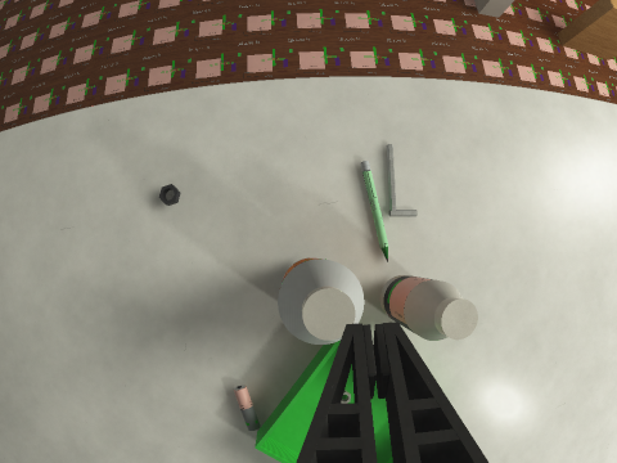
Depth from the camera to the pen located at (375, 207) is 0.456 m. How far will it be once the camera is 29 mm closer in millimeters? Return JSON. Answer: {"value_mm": 427}
